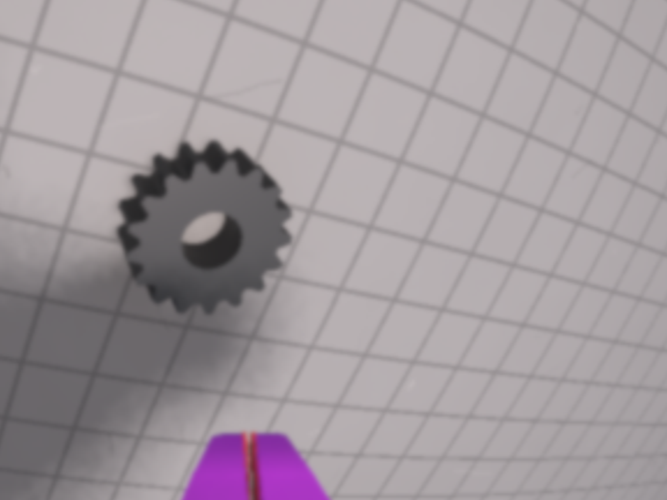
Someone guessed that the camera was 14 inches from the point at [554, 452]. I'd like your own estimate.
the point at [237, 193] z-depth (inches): 6
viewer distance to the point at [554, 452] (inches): 11
